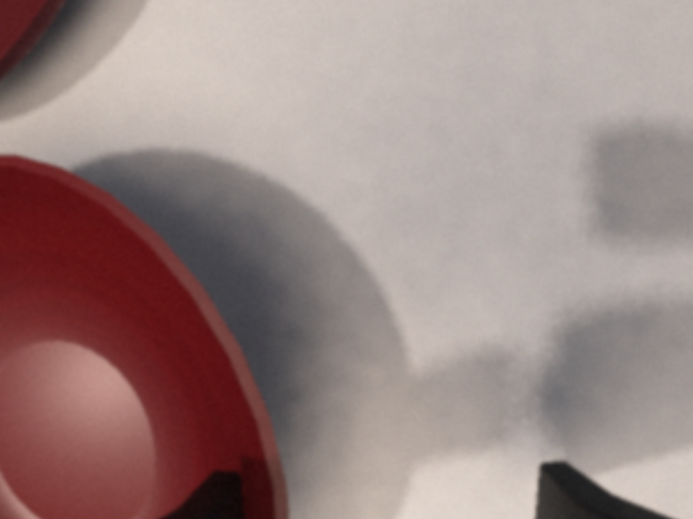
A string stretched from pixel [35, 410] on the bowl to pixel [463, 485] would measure 6 inches.
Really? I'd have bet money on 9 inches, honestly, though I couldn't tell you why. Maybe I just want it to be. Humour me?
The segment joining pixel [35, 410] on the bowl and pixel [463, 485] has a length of 6 inches.
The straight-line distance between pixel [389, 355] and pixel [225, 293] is 2 inches.
